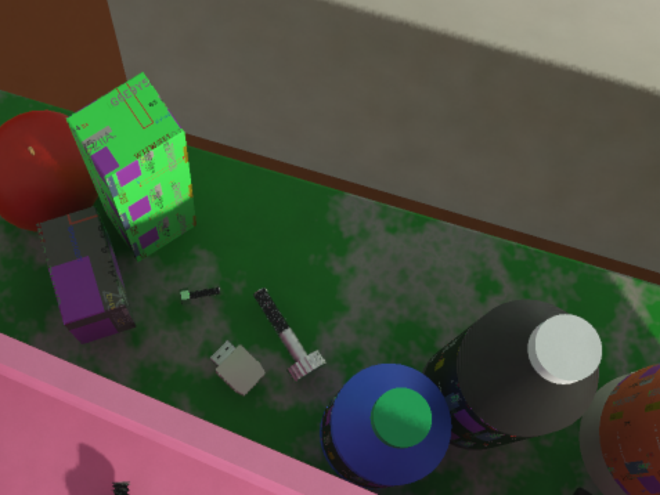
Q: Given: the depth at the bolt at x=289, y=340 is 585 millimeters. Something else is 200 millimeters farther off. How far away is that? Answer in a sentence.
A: That would be 785 millimeters.
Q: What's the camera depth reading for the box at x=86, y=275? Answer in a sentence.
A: It's 543 millimeters away.
